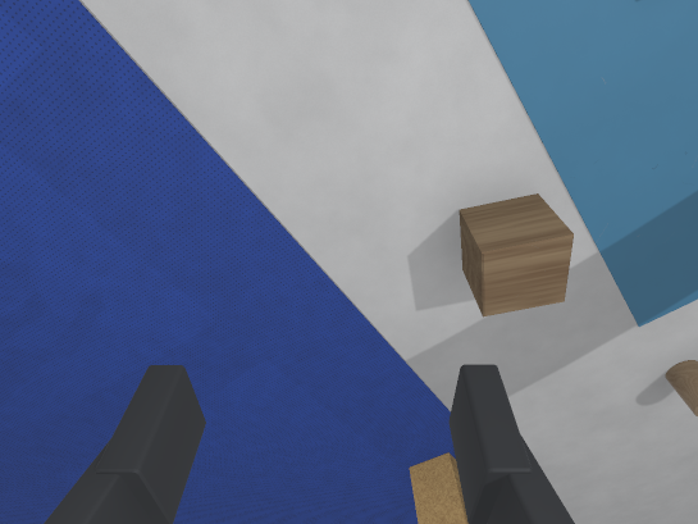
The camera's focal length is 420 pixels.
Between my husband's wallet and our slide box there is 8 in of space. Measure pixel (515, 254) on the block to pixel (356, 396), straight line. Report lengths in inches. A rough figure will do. 59 in
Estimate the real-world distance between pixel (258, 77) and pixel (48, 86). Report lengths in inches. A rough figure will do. 38 in
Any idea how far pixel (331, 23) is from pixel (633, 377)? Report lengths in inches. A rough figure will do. 18 in
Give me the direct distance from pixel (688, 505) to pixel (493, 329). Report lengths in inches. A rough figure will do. 23 in
